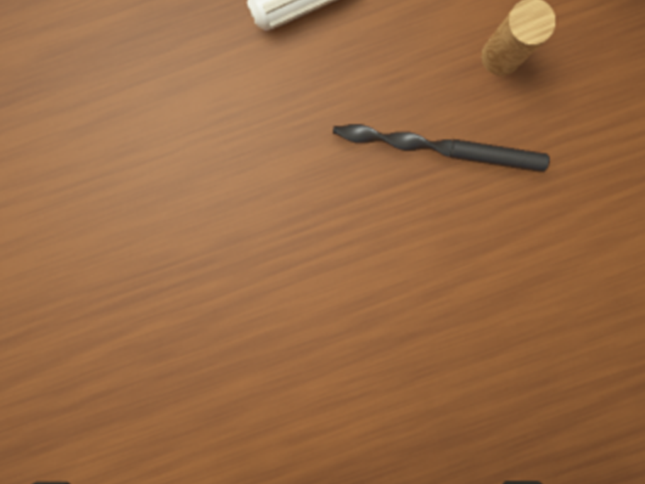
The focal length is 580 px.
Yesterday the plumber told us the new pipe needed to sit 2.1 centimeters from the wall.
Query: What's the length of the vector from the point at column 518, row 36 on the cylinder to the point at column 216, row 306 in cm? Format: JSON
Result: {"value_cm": 16.9}
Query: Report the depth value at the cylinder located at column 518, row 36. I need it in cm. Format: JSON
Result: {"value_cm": 22.5}
